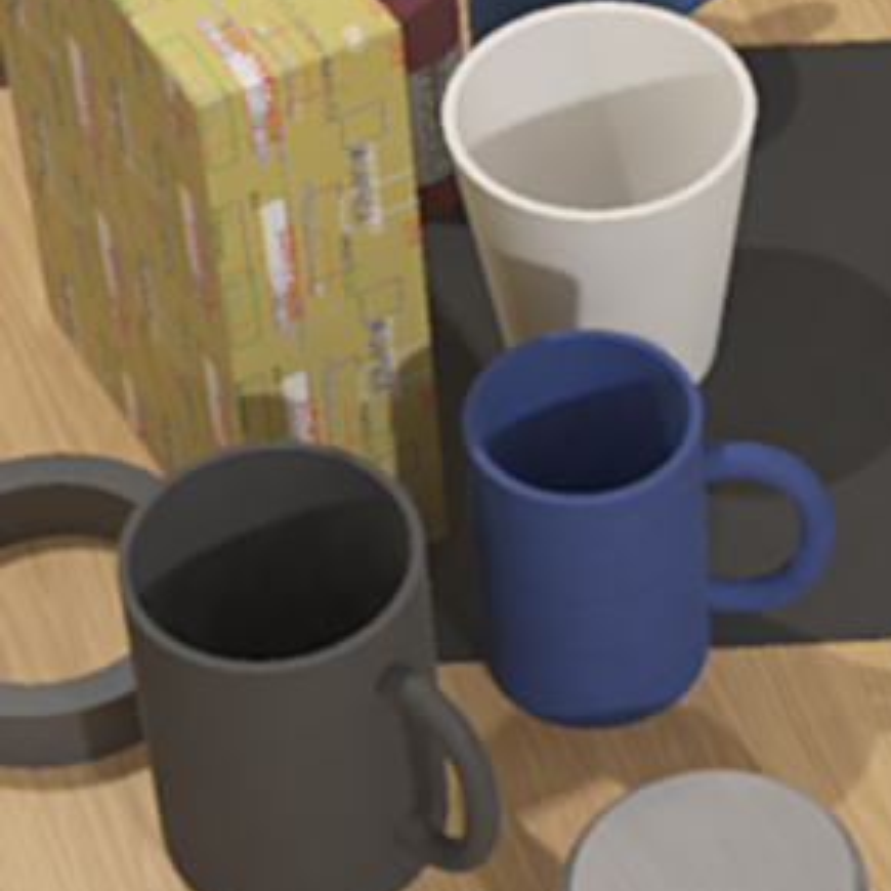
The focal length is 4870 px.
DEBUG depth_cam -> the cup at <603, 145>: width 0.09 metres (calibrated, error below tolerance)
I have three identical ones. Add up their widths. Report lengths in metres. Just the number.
0.27
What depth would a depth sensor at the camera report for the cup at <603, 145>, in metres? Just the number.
1.6
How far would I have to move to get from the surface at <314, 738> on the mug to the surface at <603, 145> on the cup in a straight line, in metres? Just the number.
0.28
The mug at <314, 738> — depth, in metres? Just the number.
1.38
